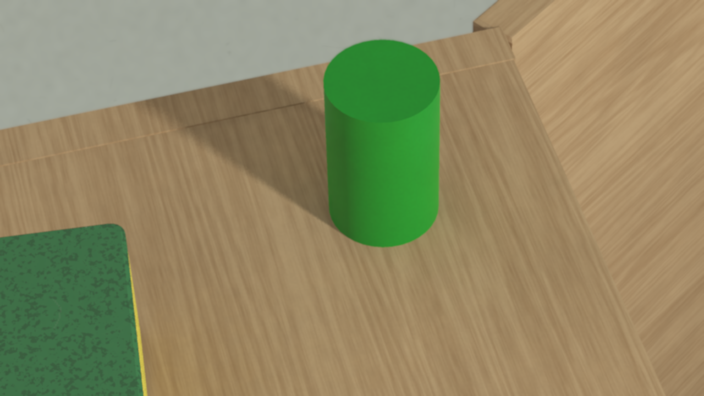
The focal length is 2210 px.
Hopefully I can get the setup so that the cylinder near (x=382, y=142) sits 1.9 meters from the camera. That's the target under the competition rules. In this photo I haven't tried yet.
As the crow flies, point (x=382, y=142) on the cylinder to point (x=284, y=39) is 1.82 meters.
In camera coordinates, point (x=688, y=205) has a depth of 0.79 meters.
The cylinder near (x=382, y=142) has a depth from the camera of 0.53 meters.
